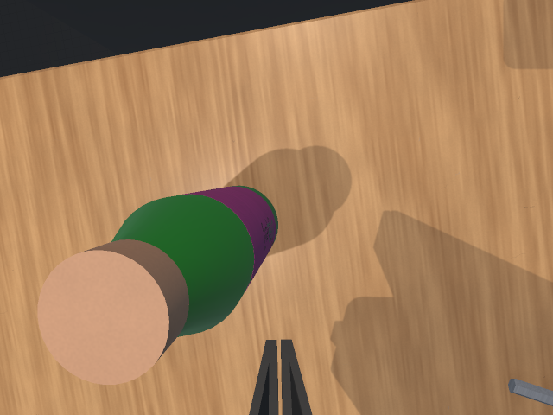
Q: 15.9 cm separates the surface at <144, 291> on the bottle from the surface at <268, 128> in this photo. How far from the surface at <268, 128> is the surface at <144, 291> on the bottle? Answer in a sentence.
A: Between the surface at <144, 291> on the bottle and the surface at <268, 128>, the distance is 15.9 cm.
